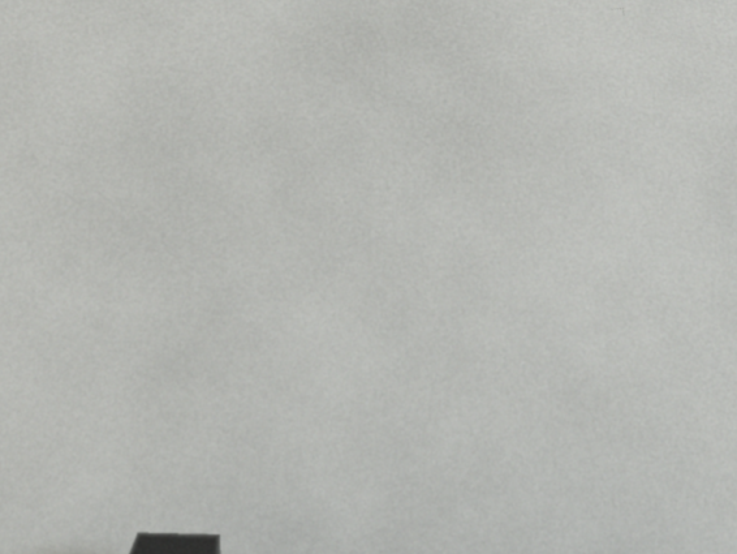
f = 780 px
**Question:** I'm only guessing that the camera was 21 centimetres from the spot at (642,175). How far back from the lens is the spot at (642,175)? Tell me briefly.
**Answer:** Close to 14 centimetres.

